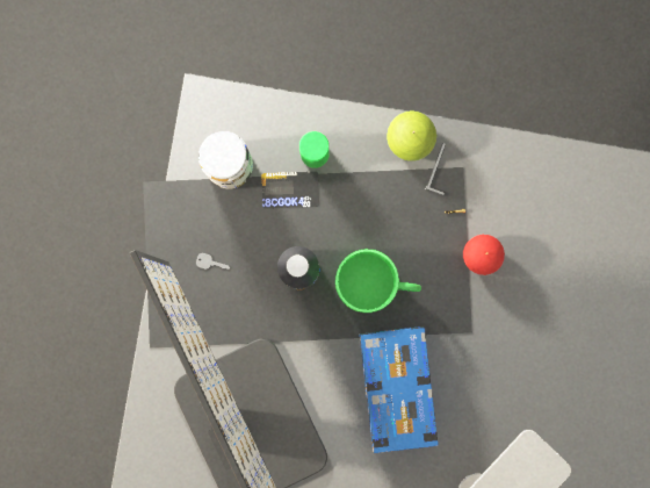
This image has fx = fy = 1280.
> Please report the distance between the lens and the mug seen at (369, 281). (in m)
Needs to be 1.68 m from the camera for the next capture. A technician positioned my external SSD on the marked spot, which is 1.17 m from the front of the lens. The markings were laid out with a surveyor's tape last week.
Around 1.94 m.
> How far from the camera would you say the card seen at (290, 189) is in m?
Around 1.96 m.
